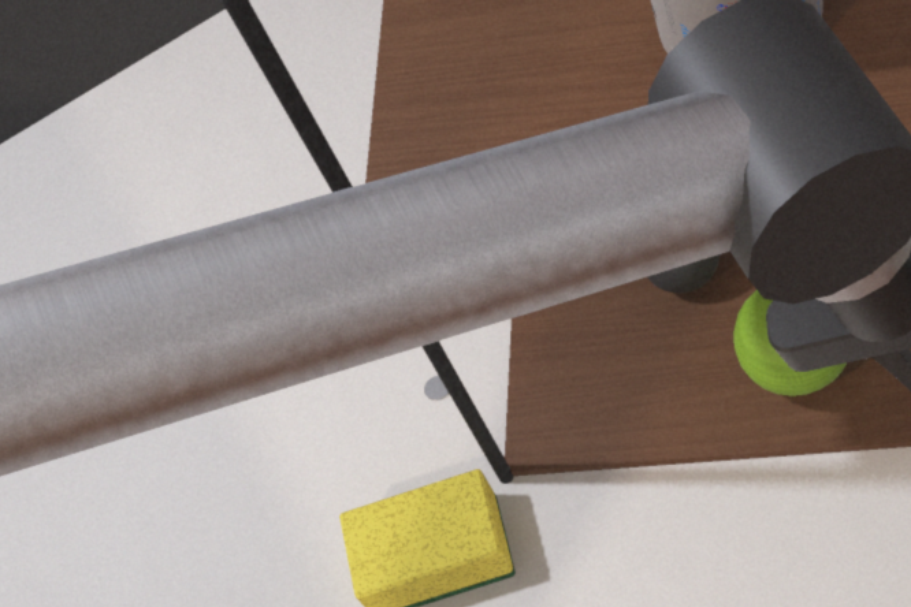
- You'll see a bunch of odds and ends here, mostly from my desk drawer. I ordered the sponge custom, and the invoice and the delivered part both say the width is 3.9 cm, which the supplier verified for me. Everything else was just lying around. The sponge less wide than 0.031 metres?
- No
